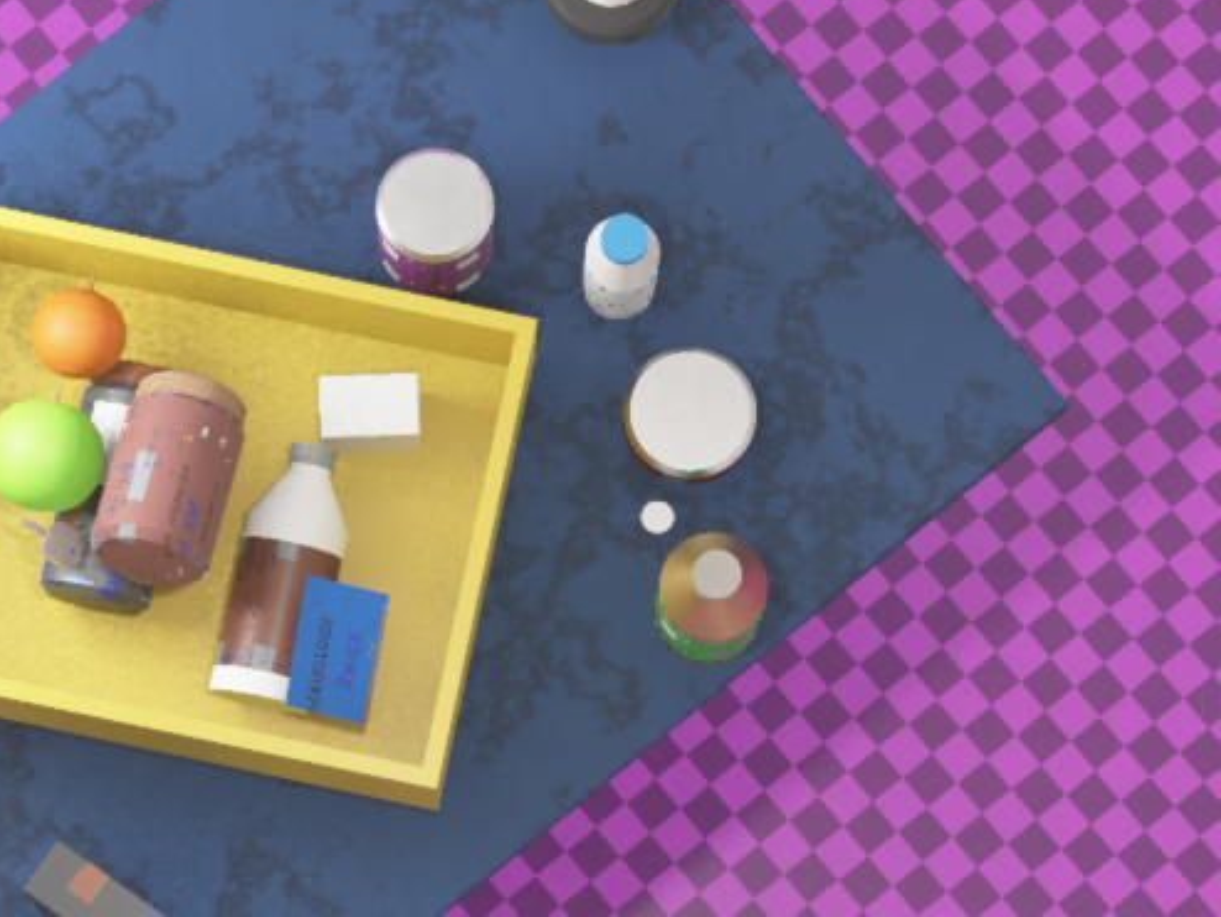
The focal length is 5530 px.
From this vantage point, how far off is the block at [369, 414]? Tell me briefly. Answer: About 349 centimetres from the camera.
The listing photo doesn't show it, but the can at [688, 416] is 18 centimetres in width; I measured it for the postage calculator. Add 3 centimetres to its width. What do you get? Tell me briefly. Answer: That comes to 21 centimetres.
